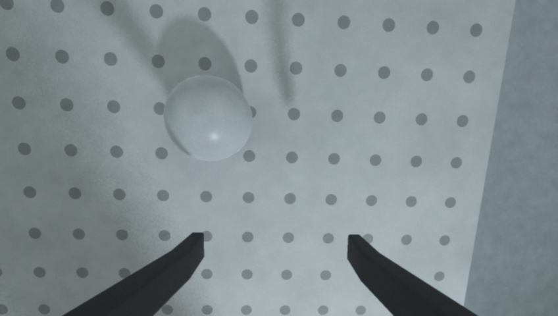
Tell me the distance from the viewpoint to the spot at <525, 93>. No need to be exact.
~104 centimeters
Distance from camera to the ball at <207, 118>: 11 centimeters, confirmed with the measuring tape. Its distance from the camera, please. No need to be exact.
11 centimeters
